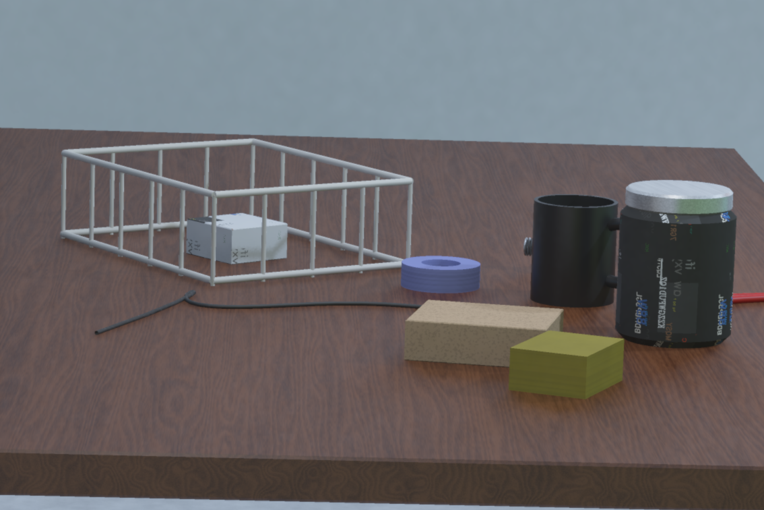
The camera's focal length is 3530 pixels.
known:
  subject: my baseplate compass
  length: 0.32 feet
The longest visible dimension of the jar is 0.4 feet.
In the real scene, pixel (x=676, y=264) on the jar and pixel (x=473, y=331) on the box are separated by 0.6 feet, point to point.
